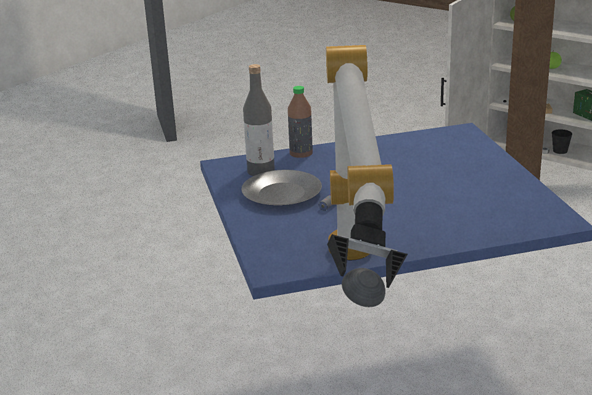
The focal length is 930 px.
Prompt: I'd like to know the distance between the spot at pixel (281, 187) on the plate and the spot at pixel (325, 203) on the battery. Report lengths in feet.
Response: Roughly 0.6 ft.

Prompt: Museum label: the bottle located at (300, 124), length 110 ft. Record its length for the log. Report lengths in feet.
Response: That 110 ft doesn't fit this picture. I'd estimate 0.7 ft.

